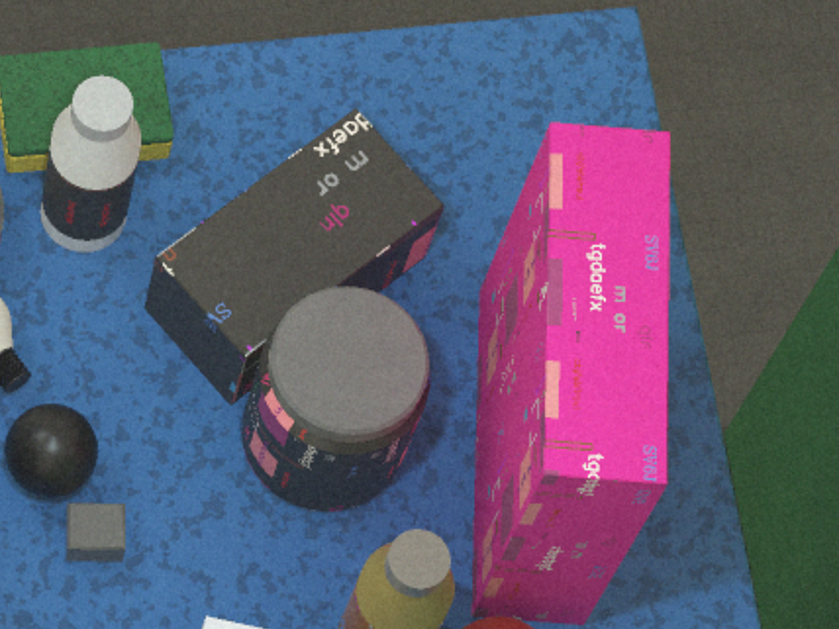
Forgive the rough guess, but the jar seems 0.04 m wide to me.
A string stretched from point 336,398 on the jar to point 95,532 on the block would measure 0.15 m.
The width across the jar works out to 0.08 m.
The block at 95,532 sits 2.05 m from the camera.
